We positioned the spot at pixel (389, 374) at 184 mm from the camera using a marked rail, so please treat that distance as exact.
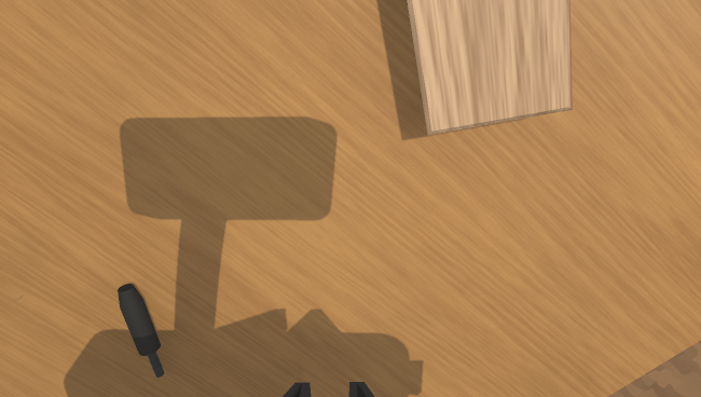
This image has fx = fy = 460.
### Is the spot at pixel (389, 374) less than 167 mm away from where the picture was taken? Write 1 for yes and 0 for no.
0

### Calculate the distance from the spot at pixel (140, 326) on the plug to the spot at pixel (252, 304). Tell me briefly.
It comes to 43 mm.

